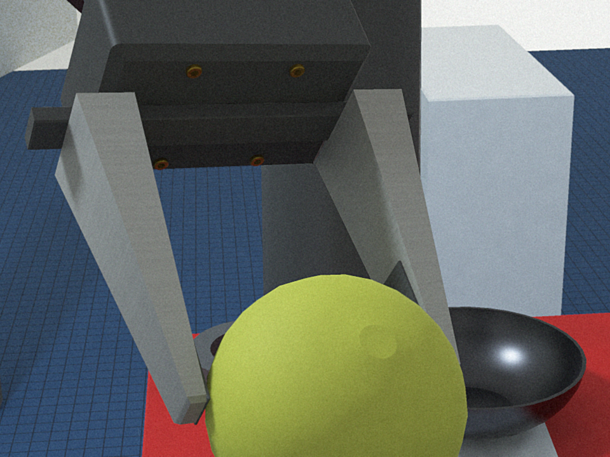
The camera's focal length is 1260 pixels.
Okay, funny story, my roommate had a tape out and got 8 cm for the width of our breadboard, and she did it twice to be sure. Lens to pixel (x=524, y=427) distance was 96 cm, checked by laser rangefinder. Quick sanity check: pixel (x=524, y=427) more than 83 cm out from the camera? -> Yes.
